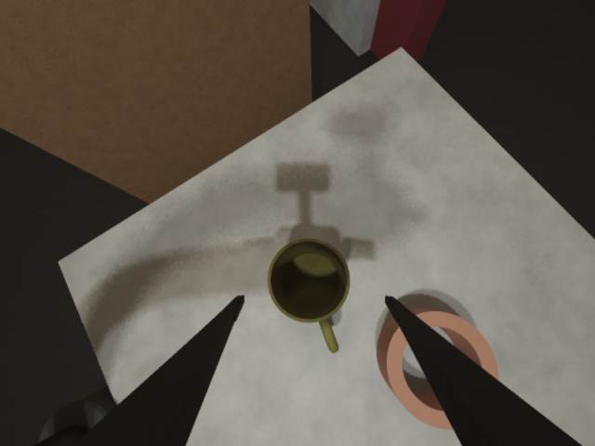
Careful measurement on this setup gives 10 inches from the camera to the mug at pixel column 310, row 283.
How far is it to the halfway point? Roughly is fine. 5 inches
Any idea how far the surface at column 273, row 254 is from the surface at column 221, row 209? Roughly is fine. 3 inches
